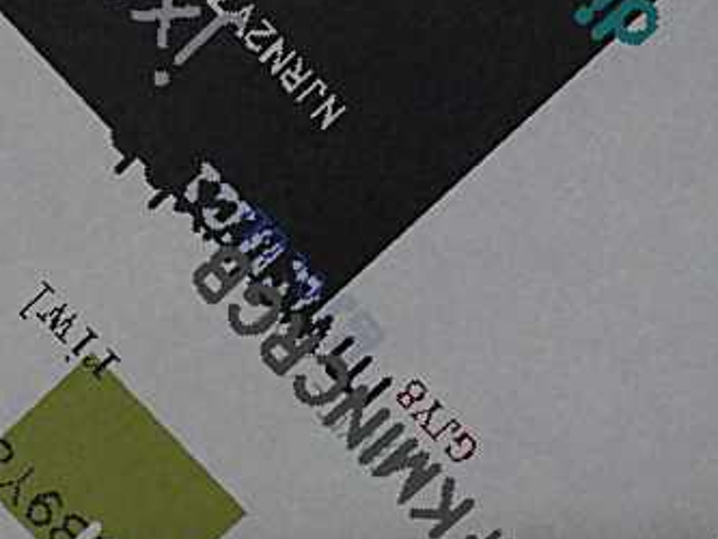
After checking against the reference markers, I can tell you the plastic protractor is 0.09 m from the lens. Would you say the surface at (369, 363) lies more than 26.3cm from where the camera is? no
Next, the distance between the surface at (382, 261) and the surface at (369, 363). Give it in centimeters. roughly 1.8cm
